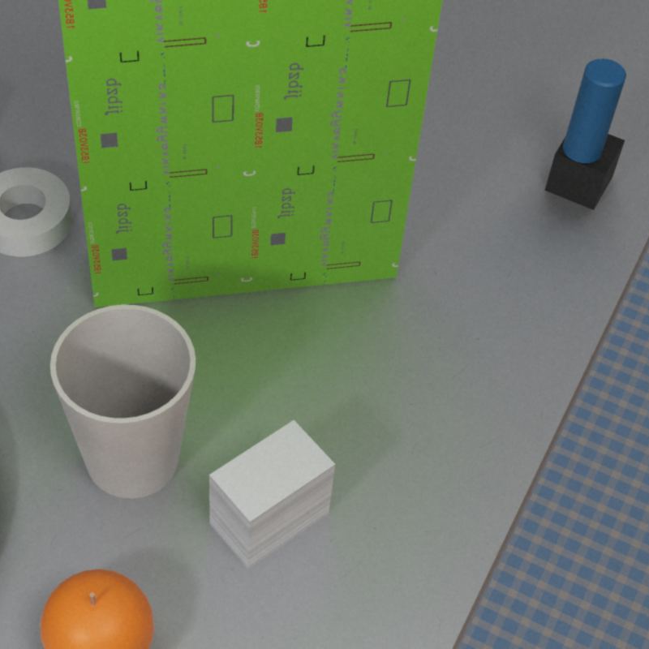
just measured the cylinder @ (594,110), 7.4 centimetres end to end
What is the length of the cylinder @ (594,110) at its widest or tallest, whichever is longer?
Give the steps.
Real size = 7.4 cm, as given
There's nothing to calculate: the length is 7.4 cm.
